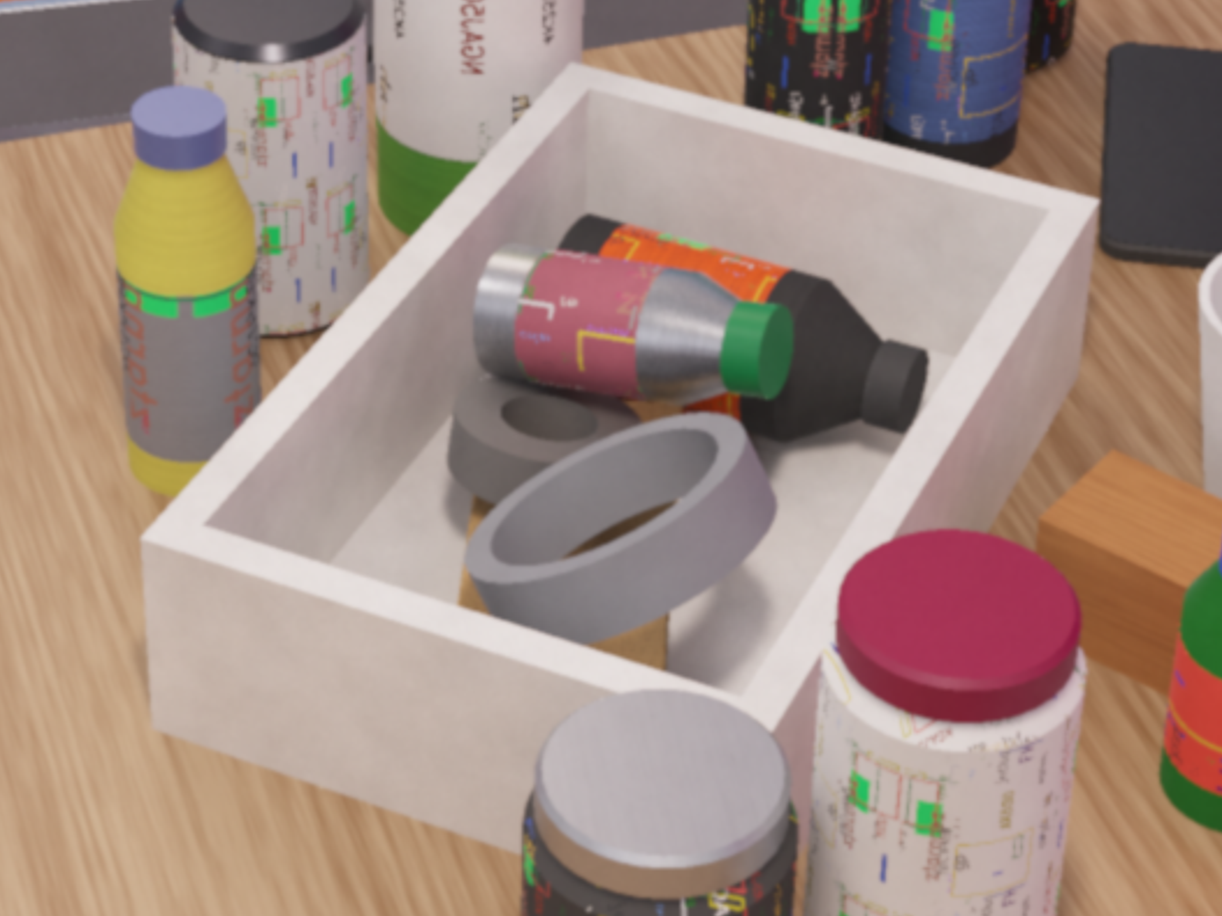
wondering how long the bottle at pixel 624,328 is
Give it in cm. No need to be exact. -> About 10 cm.
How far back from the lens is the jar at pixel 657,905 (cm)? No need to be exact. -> About 91 cm.
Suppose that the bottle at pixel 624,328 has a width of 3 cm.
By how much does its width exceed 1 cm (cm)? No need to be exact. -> 2 cm.
